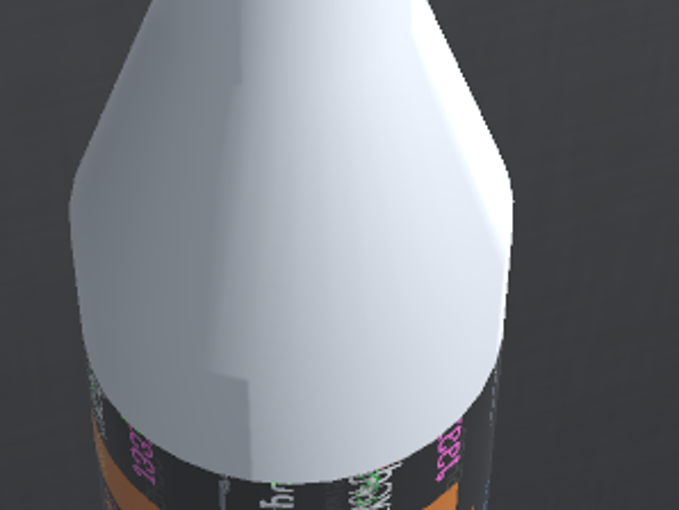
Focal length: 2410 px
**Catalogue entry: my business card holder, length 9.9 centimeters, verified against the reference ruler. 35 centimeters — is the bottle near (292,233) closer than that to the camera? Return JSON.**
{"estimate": true}

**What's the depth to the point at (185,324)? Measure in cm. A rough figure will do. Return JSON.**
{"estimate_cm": 31}

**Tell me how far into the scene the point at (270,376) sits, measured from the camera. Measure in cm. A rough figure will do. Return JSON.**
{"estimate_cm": 31}

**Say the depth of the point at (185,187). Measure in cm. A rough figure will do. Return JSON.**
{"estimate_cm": 30}

